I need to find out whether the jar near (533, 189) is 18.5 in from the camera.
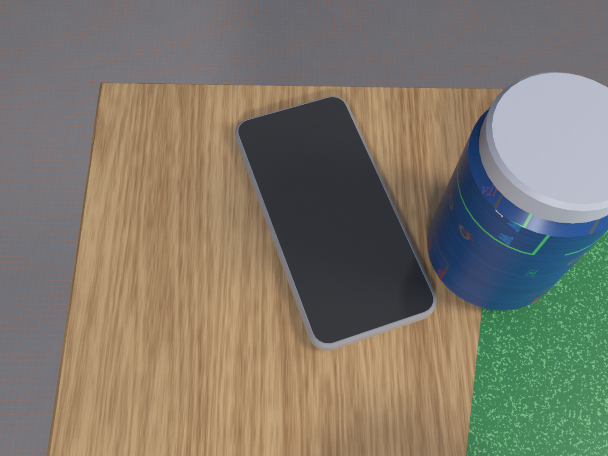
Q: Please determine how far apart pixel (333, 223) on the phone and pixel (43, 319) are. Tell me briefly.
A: About 31.1 in.
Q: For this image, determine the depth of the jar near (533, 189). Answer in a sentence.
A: The jar near (533, 189) sits about 11.1 in away.
